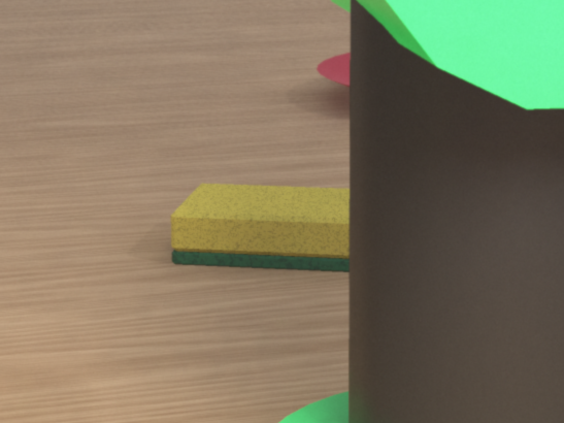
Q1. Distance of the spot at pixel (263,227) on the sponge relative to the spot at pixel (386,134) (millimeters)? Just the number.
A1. 340

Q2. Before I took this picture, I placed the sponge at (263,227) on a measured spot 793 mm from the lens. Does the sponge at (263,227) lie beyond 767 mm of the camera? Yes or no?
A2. Yes.

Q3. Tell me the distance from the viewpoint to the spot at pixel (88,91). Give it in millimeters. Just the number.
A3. 1247

